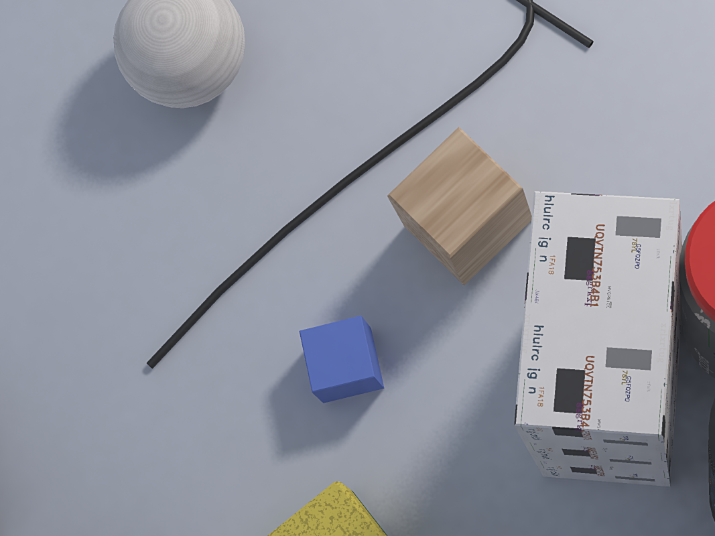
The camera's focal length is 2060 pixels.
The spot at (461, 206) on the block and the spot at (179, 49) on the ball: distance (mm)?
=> 163 millimeters
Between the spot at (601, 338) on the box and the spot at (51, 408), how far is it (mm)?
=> 326 millimeters
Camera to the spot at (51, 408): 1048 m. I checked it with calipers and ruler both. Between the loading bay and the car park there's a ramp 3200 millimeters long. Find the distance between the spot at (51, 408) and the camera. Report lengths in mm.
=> I think there's been a mix-up: it looks like 1048 millimeters, not 1048 m.
